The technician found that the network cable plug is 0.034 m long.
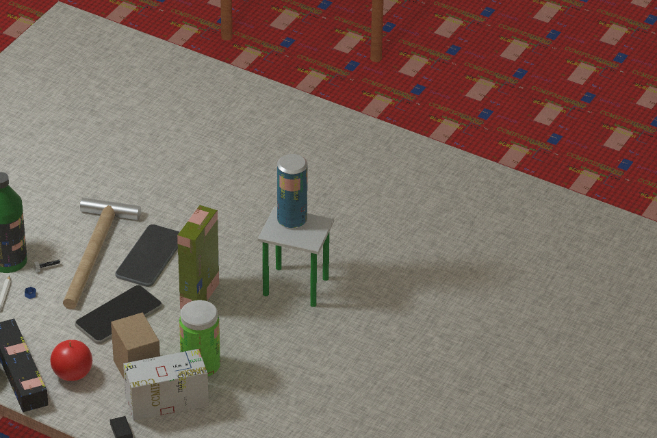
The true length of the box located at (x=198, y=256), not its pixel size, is 0.17 m.
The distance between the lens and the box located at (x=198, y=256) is 4.35 m.
